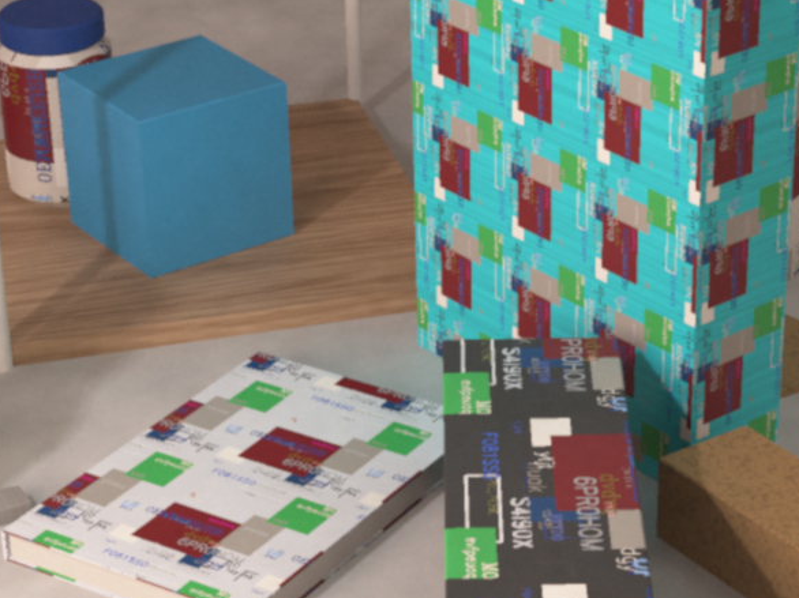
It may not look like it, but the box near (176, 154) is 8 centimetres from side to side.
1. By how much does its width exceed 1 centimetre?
7 centimetres
